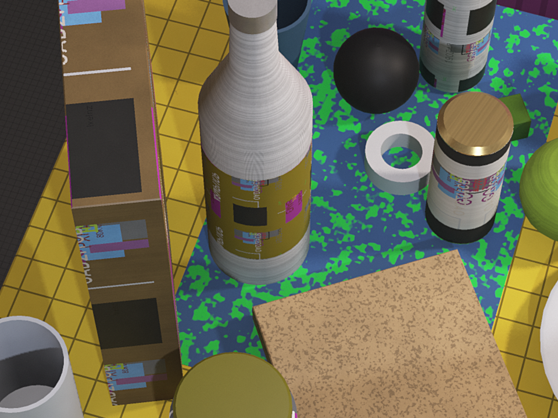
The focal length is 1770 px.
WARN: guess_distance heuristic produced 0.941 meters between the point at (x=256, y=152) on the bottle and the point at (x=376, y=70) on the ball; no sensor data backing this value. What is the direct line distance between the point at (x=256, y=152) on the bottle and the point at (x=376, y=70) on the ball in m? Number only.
0.214
